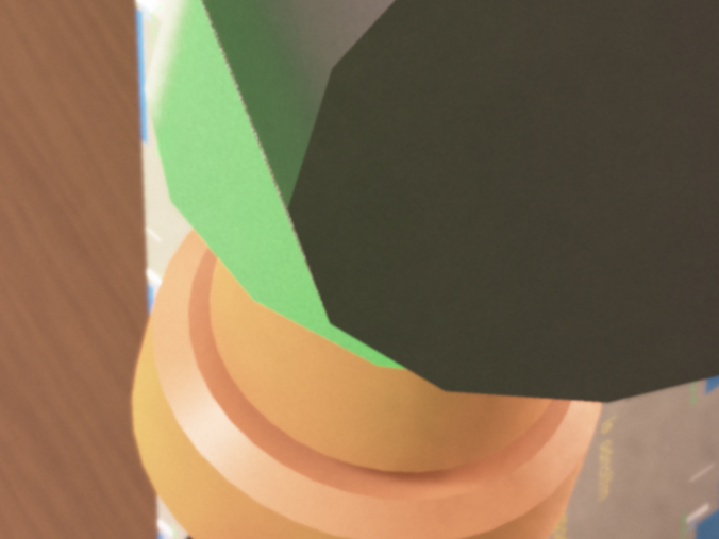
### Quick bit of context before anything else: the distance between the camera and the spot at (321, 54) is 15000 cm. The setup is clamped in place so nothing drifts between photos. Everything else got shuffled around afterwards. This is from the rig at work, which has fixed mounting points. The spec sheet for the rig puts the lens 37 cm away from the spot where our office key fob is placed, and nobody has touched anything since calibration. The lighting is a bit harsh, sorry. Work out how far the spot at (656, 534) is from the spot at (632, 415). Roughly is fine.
4 cm

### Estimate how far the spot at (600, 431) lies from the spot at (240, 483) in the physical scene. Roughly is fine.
31 cm

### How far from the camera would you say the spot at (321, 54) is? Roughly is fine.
That 15000 cm doesn't fit this picture. I'd estimate 67 cm.

